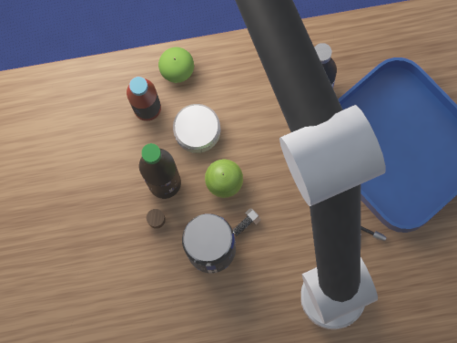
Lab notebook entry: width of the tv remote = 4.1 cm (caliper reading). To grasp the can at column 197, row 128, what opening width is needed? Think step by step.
Distance ≈ 179.6 cm
Edges: (173, 128), (219, 128)
Apparent size = 219 - 173 = 46 px
Focal length ≈ 1000 px
Real size = distance × apparent size / focal length = 179.6 × 46 / 1000 = 8.3 cm
